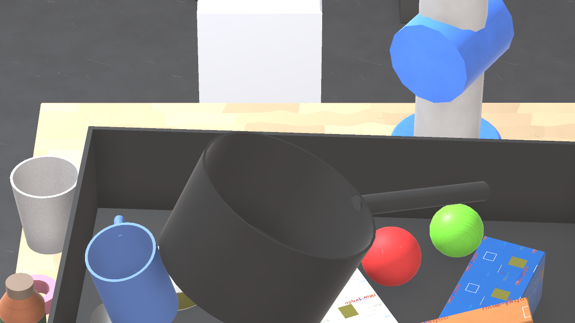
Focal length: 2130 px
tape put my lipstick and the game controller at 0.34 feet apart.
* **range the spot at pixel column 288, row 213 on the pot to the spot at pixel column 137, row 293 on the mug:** 0.7 feet
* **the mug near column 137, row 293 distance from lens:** 7.2 feet
